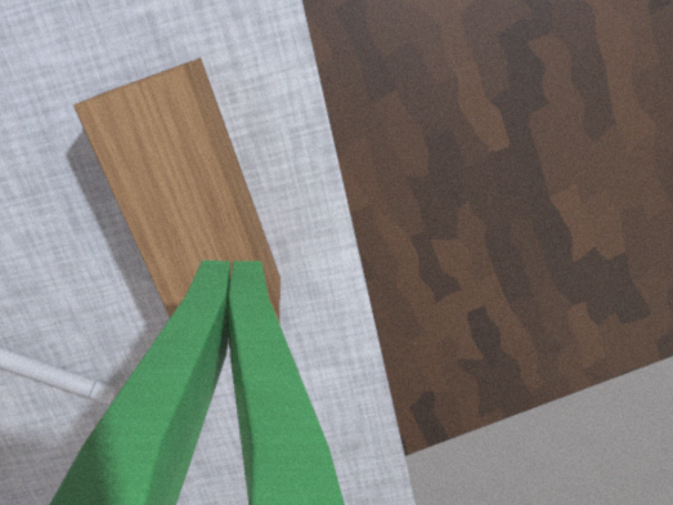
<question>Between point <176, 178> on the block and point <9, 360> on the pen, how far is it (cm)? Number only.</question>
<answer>15.4</answer>
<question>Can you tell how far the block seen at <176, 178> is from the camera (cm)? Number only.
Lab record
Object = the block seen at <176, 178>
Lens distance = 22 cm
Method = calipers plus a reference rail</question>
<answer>22</answer>
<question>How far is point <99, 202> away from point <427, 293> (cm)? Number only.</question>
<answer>17.2</answer>
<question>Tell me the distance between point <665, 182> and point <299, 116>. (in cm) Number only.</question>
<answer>17.8</answer>
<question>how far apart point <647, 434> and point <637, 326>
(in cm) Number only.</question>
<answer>101.5</answer>
